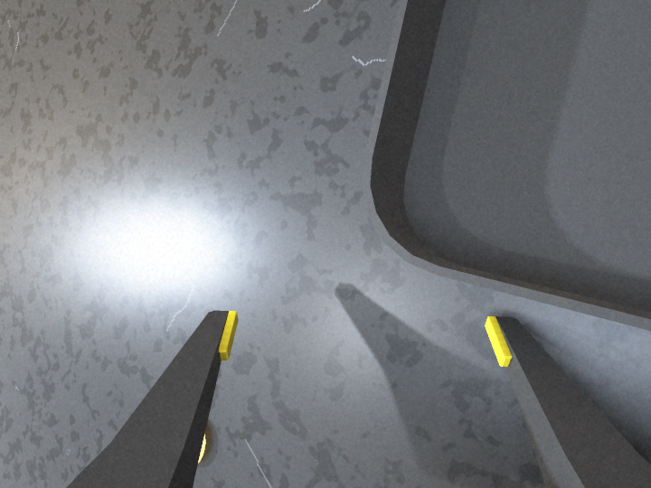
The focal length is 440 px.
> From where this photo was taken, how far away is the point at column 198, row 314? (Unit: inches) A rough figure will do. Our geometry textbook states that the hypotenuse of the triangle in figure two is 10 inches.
7 inches
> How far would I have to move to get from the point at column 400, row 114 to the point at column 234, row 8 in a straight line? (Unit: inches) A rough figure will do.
4 inches
